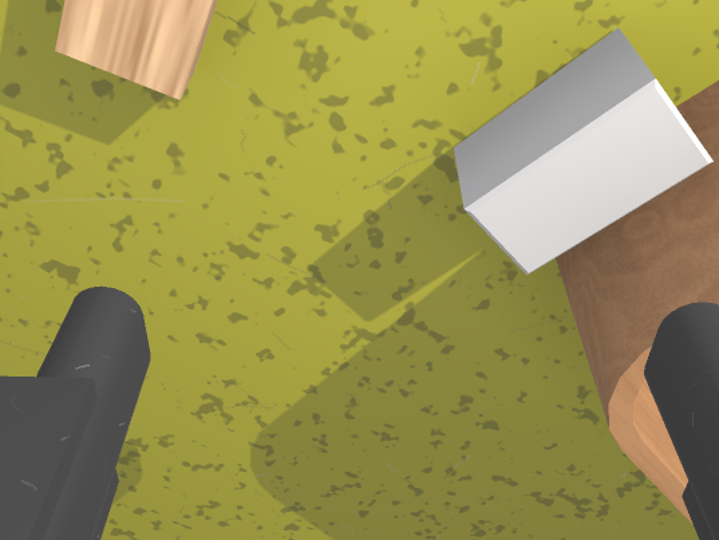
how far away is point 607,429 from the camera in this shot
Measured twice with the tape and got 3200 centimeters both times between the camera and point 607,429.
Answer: That 3200 centimeters doesn't fit this picture. I'd estimate 32.7 centimeters.
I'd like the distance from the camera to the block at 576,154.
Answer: Somewhere near 20.2 centimeters.
